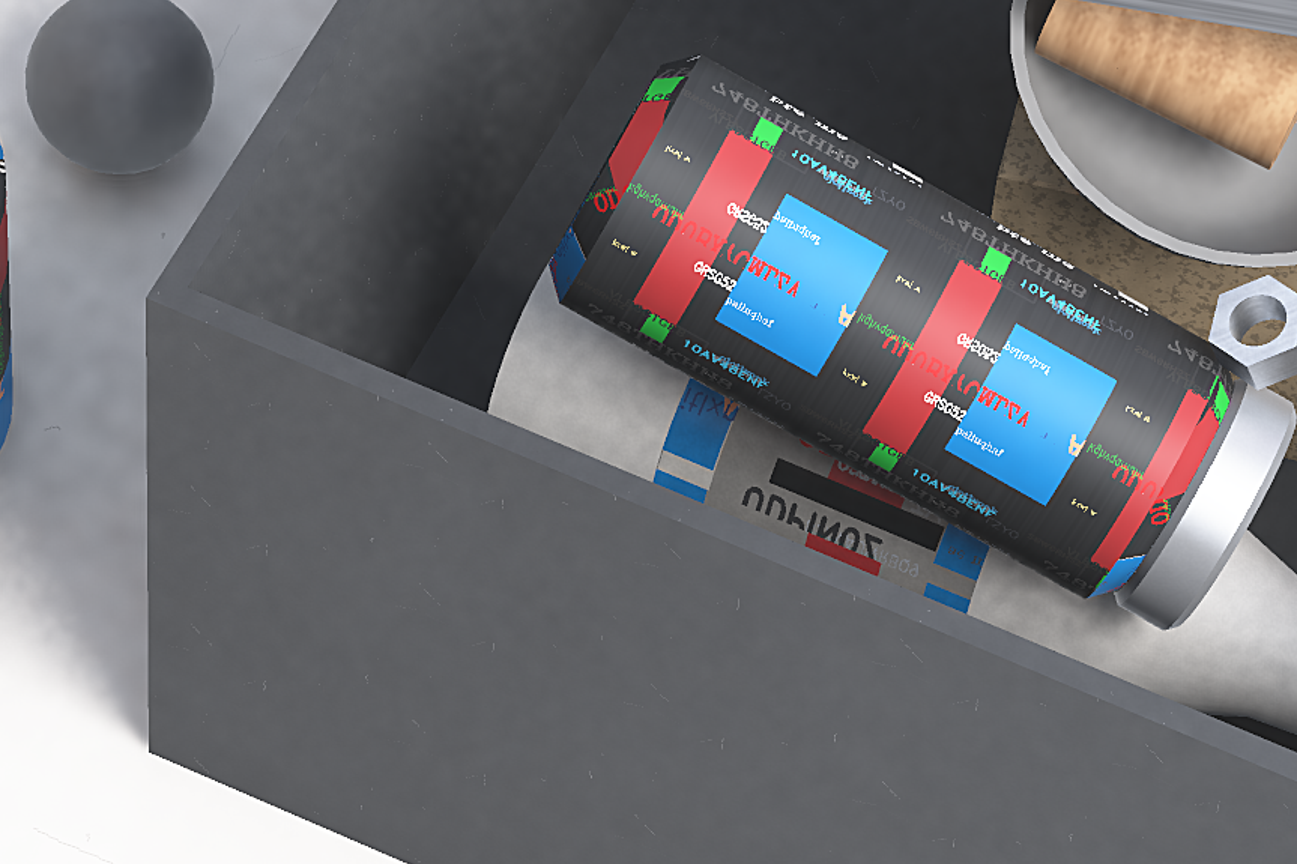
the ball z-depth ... 1.6 m
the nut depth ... 1.5 m
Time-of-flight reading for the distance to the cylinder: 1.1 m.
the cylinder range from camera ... 1.1 m
